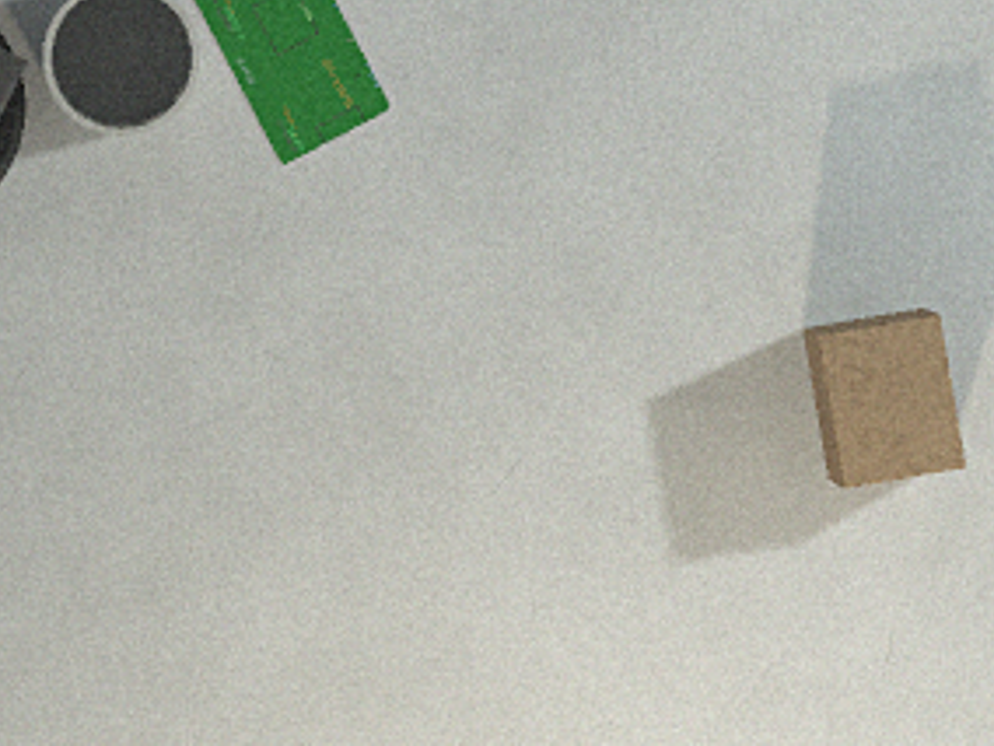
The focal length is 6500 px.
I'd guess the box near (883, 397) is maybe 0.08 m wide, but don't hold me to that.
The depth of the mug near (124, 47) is 2.82 m.
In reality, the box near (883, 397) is 0.06 m wide.
